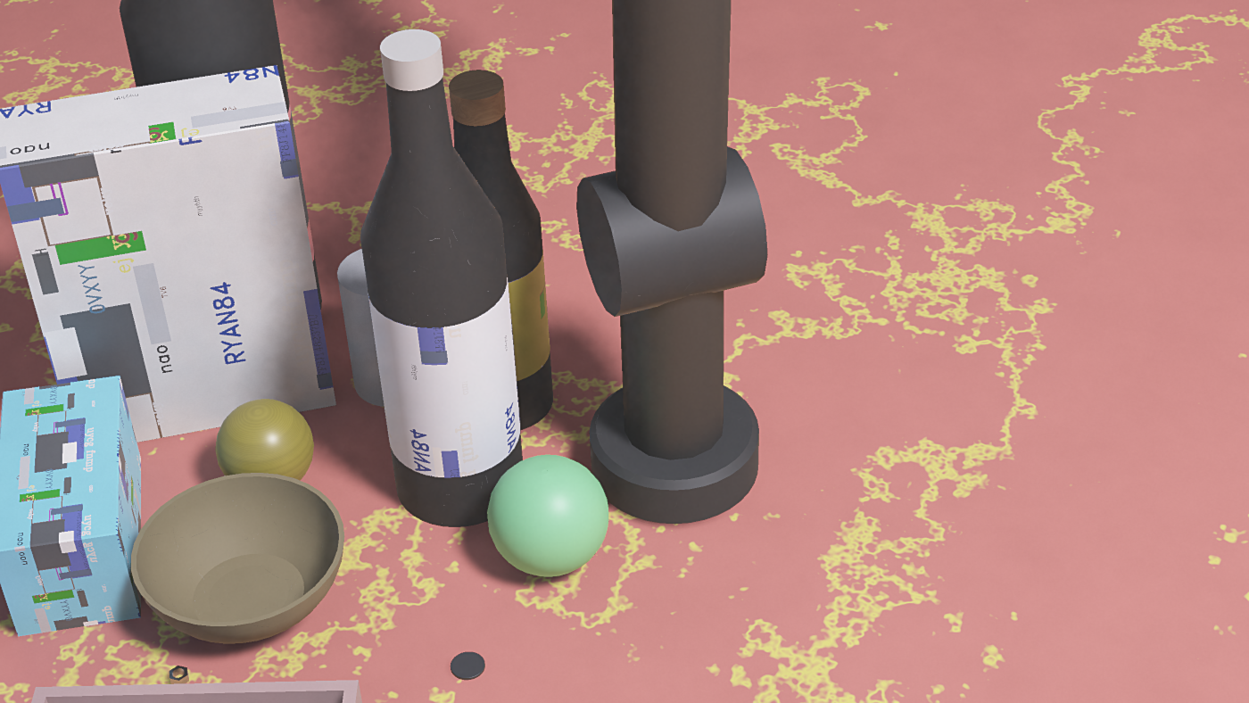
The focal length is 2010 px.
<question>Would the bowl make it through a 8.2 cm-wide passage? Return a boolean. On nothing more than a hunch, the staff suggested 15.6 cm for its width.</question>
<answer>false</answer>
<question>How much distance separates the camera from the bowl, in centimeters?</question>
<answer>The bowl sits about 114.4 cm away.</answer>
